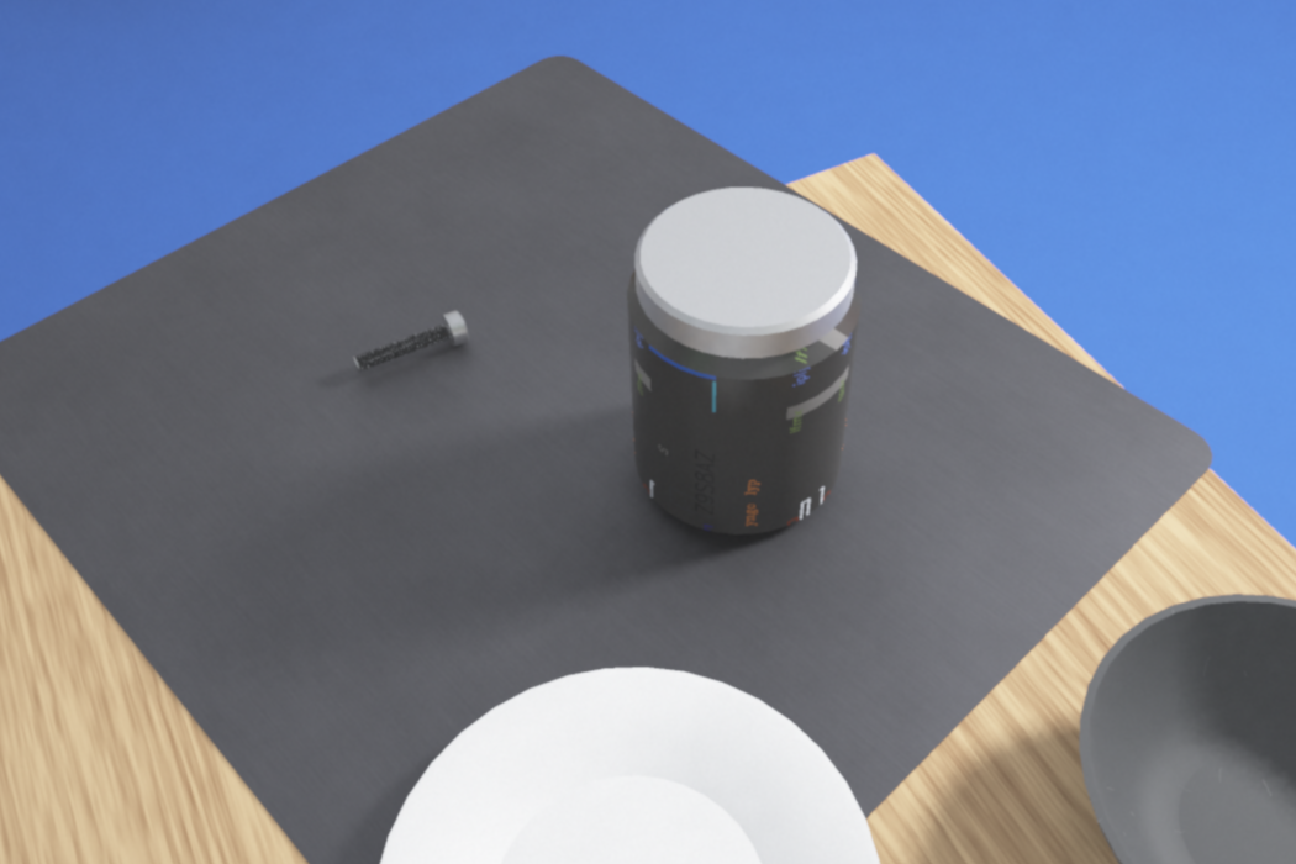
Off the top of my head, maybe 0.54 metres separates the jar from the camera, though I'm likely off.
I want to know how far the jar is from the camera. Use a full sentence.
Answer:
The jar sits 0.454 metres from the camera.
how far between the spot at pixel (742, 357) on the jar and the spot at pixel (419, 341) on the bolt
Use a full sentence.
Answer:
In the real scene, the spot at pixel (742, 357) on the jar and the spot at pixel (419, 341) on the bolt are separated by 0.195 metres, point to point.
